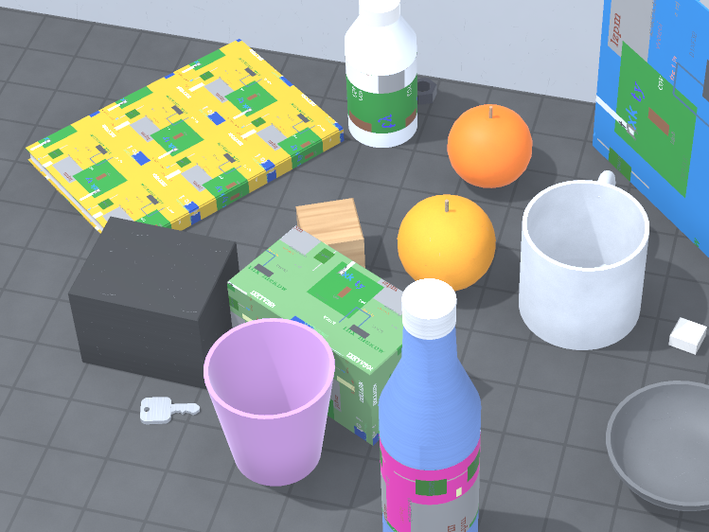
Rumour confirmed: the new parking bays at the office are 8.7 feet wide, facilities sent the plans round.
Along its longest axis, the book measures 0.7 feet.
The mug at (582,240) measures 0.3 feet across.
